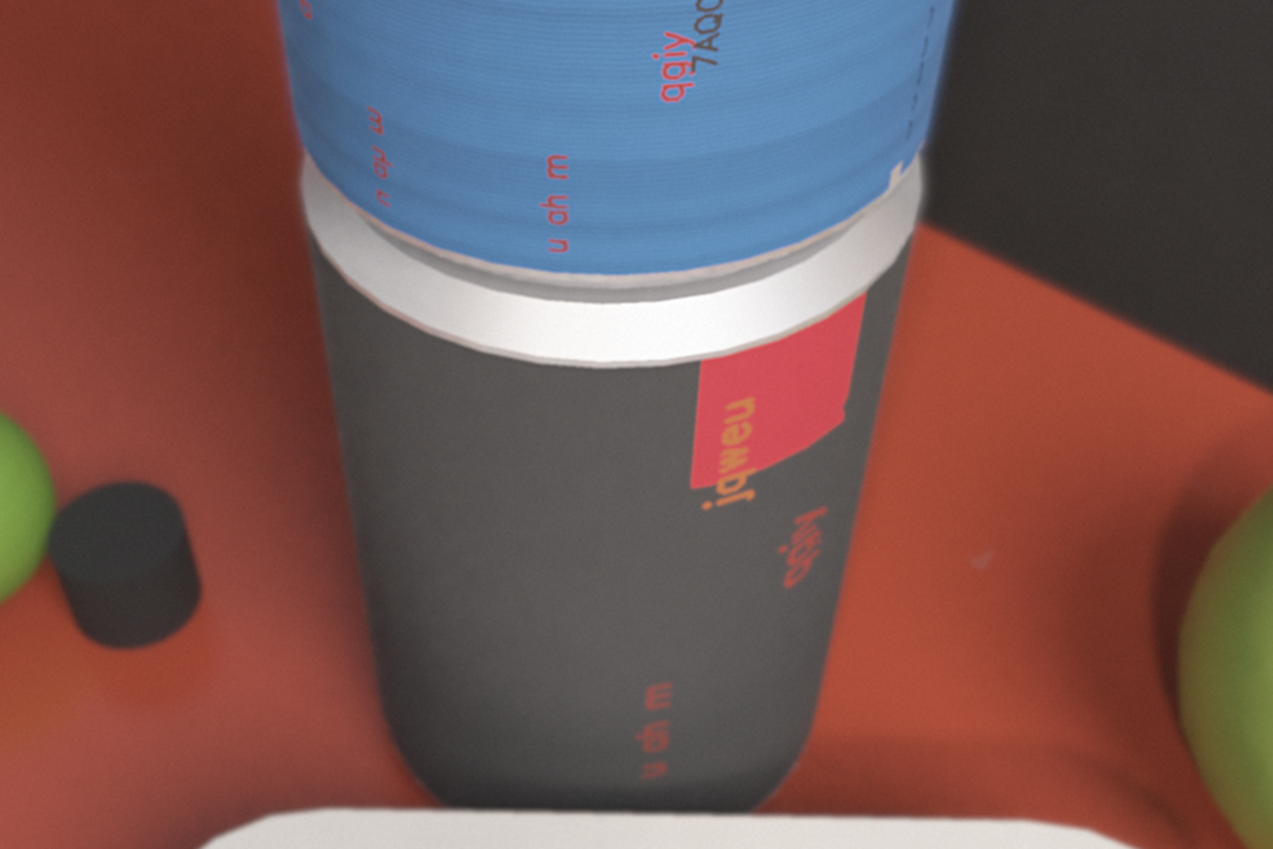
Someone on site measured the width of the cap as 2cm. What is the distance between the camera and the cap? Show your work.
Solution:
Physical span ~ 2.0 cm (given)
Opposite edges: (61, 587), (190, 544)
Span in the image = sqrt((190 - 61)**2 + (587 - 544)**2) = 136 px
Focal length ~ 1510 px
Distance = focal length * physical span / span in the image = 1510 * 2.0 / 136 = 22.2 cm
